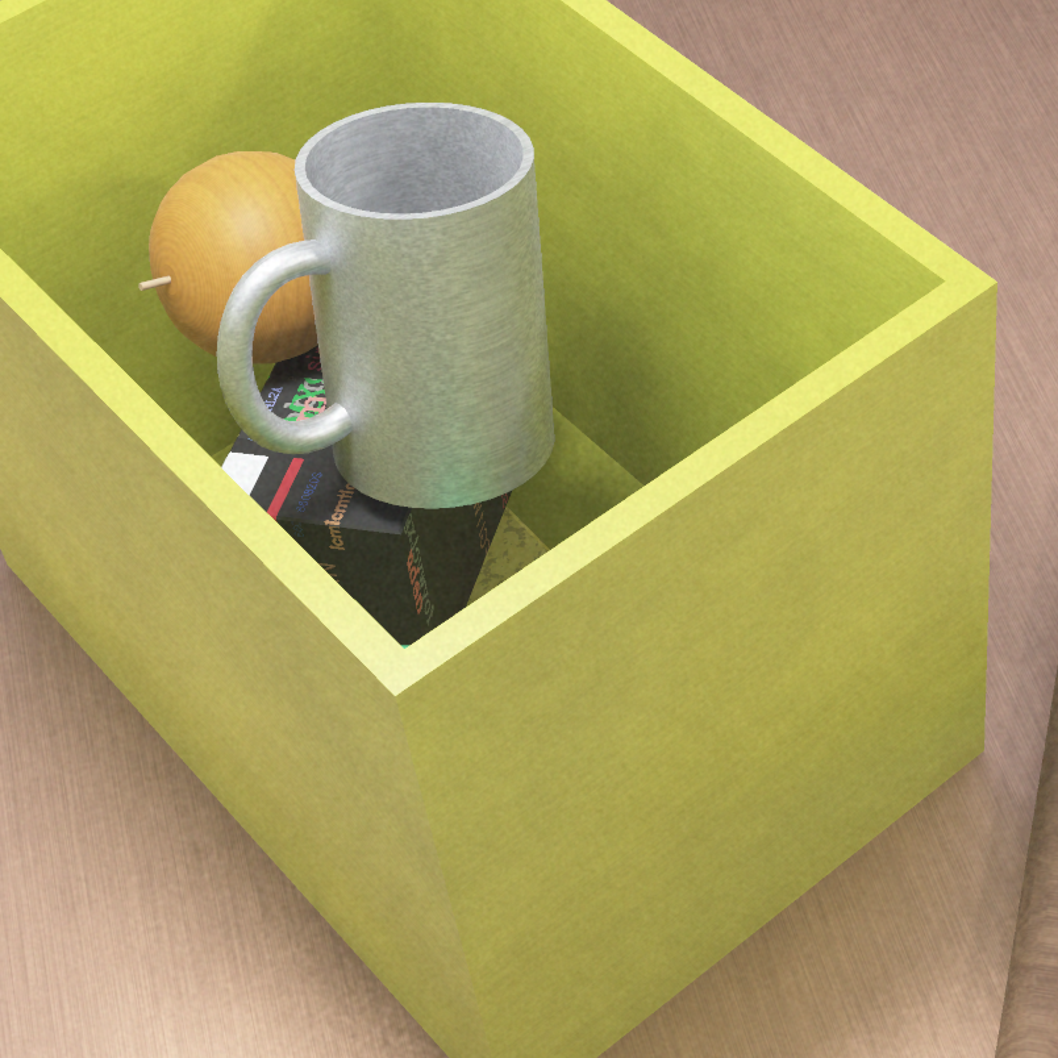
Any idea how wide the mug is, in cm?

9.5 cm

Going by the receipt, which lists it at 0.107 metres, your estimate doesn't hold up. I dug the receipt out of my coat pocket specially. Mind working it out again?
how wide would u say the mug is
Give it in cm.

10.7 cm

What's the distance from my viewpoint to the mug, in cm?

82.3 cm

